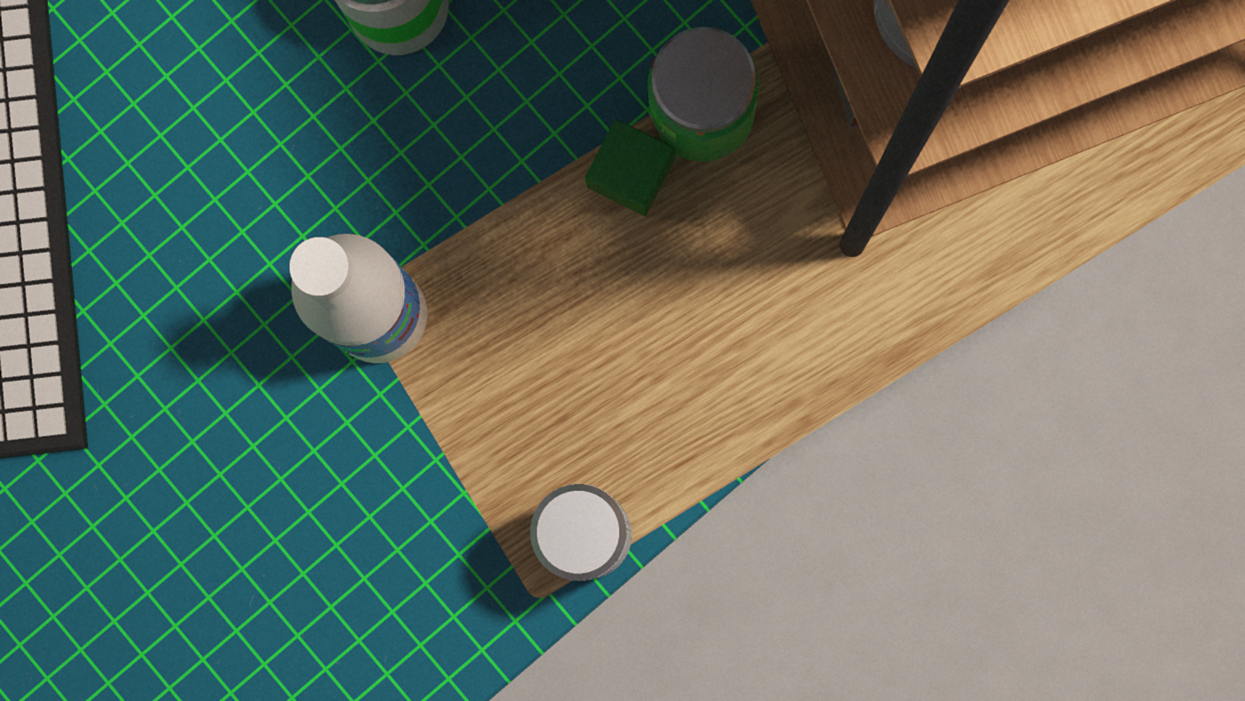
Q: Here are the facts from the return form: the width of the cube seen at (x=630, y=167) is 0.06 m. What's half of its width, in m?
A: 0.03 m
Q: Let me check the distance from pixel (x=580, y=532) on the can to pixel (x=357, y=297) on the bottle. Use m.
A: 0.25 m
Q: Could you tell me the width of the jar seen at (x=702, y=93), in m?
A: 0.09 m
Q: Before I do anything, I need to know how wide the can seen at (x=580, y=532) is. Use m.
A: 0.08 m
